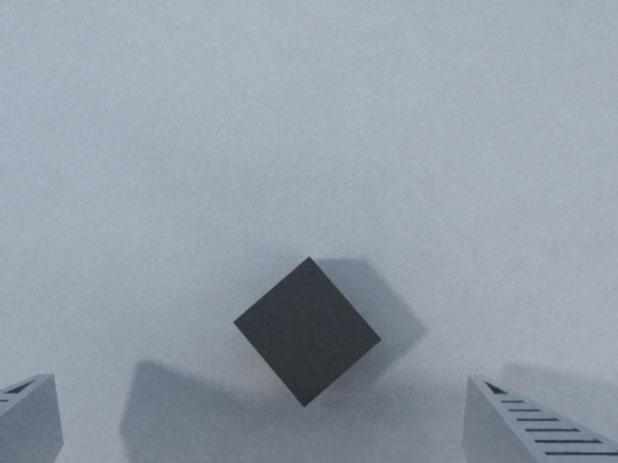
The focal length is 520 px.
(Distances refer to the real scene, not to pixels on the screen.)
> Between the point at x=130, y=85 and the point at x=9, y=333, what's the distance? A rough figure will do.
7 cm
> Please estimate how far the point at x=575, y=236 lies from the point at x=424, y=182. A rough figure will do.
4 cm
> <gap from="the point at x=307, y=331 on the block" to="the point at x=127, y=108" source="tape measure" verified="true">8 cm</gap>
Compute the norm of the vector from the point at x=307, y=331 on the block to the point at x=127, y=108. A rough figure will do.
8 cm
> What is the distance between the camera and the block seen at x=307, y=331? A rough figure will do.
12 cm
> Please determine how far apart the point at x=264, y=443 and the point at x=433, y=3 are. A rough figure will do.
13 cm
